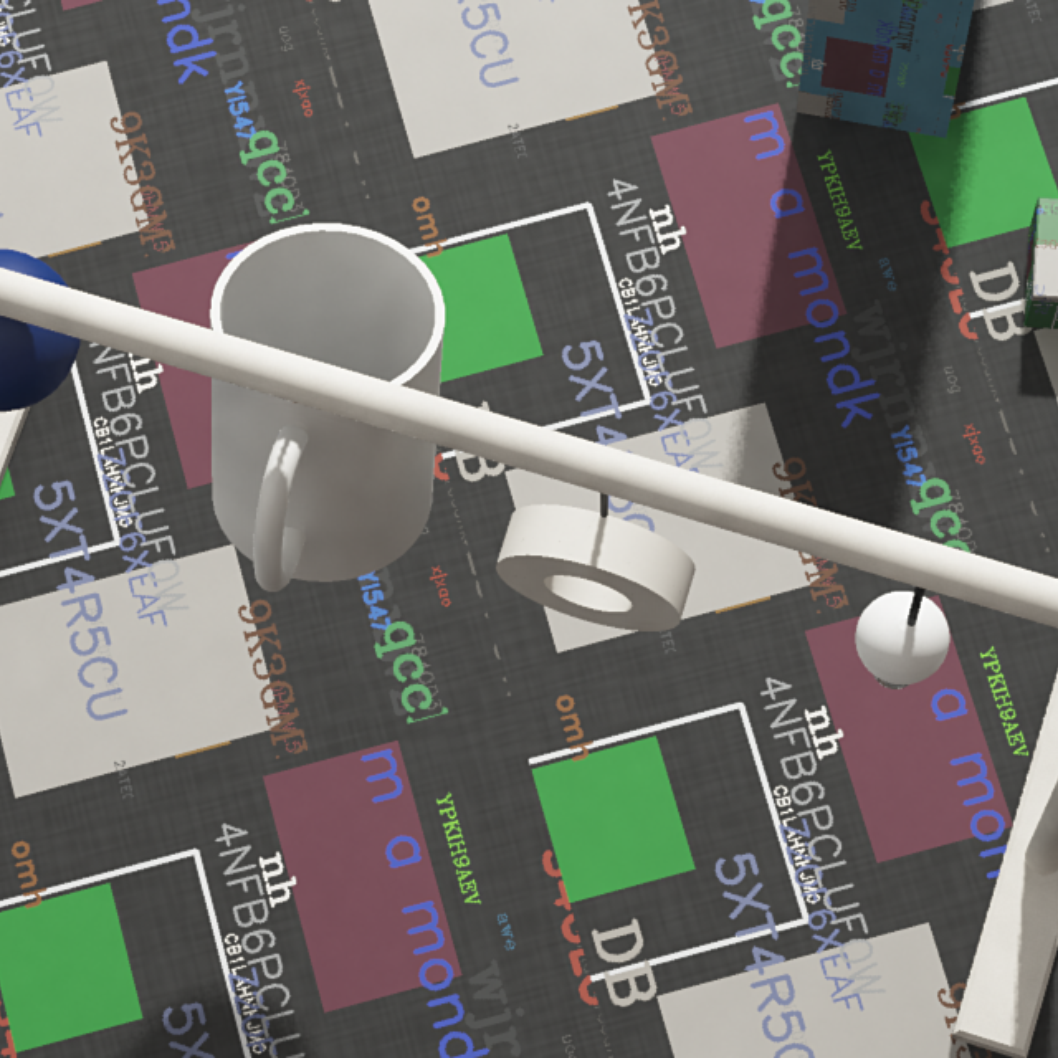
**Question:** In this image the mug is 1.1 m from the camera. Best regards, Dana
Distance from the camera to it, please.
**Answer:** 1.1 m.

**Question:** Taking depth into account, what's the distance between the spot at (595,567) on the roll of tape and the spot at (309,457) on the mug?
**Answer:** 0.1 m.

